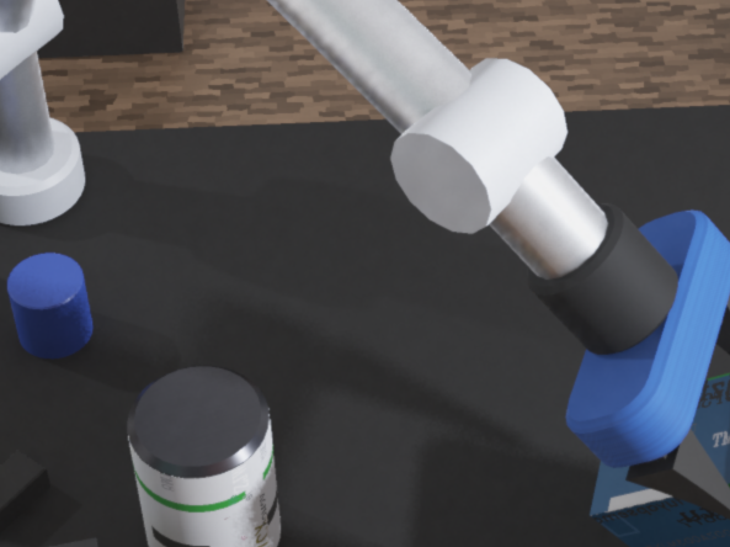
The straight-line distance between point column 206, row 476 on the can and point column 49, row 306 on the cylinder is 21 cm.
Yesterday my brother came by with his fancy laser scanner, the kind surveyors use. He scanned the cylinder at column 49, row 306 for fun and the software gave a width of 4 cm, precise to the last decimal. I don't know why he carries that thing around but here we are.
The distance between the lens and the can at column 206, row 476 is 99 cm.
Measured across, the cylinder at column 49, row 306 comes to 4 cm.
